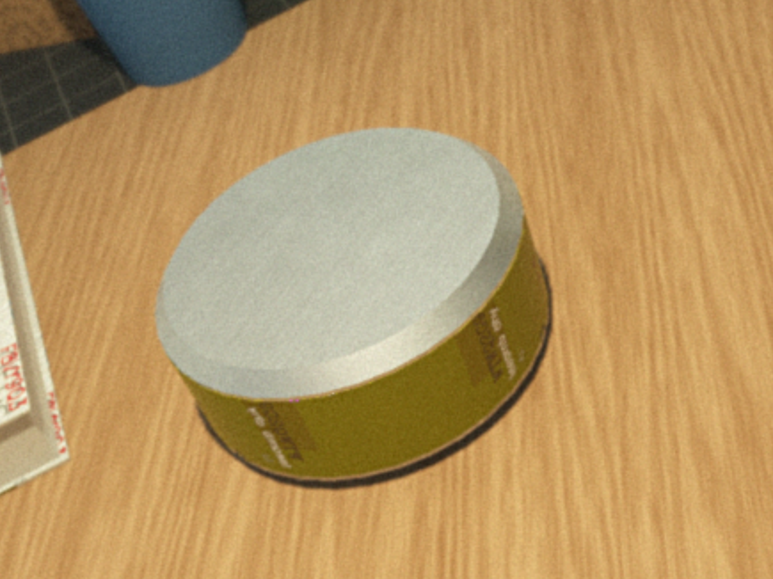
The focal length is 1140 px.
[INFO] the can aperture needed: 8 cm
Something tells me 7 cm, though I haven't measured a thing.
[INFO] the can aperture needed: 8 cm
